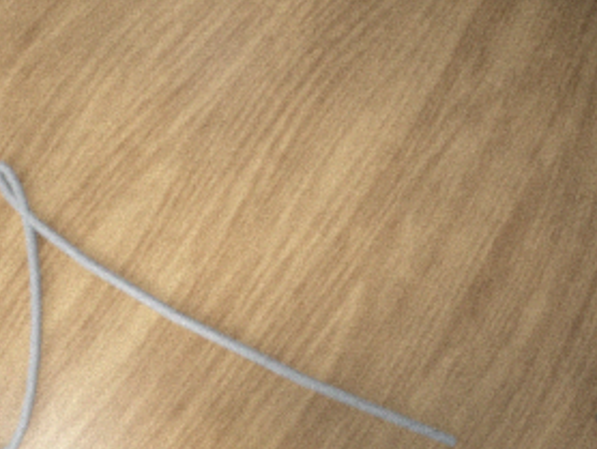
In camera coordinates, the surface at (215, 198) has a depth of 19 centimetres.
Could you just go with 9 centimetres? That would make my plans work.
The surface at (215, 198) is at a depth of 19 centimetres.
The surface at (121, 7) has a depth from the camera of 20 centimetres.
